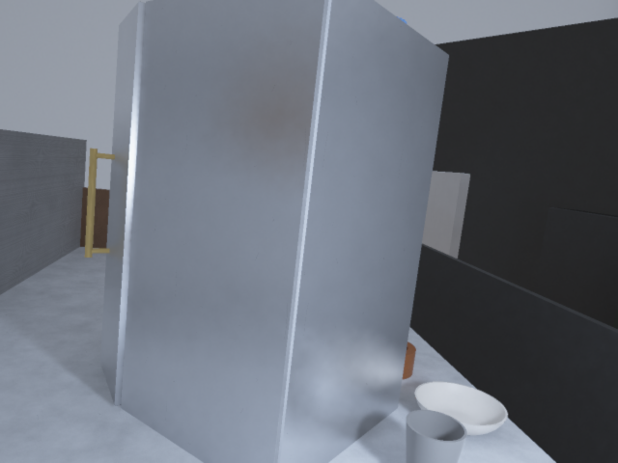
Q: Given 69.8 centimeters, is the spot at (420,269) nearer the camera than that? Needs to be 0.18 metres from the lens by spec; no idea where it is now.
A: No.
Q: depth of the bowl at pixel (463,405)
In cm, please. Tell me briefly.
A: About 79.3 centimeters.
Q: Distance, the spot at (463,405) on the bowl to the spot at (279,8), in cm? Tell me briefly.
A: Just about 66.7 centimeters.
